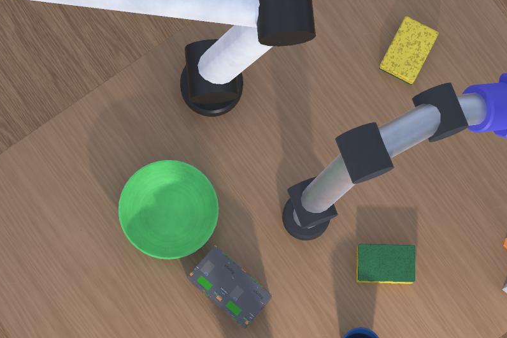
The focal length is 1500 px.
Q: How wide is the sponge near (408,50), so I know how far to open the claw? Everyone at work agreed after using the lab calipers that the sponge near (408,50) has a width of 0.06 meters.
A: 0.06 meters
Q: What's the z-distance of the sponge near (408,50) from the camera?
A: 2.44 meters
